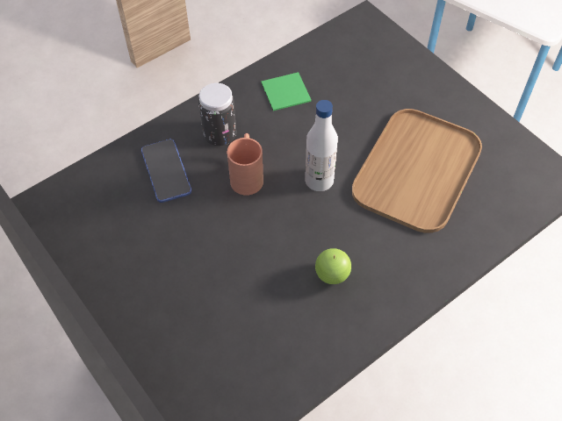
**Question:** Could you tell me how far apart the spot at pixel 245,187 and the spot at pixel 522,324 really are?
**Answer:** 1.22 meters.

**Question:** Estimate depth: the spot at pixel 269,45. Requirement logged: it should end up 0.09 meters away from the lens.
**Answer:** 2.97 meters.

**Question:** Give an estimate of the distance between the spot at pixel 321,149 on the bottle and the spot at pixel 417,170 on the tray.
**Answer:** 0.25 meters.

